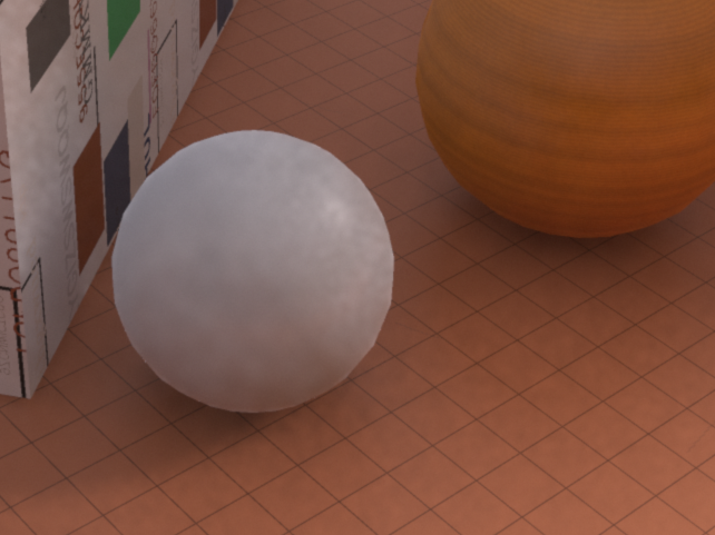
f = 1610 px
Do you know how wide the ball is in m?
0.041

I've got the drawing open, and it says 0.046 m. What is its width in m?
0.046

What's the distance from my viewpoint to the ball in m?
0.251

